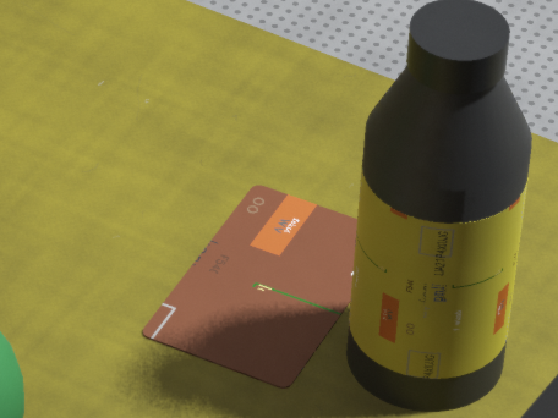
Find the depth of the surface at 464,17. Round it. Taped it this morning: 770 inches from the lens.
That 770 inches doesn't fit this picture. I'd estimate 40 inches.

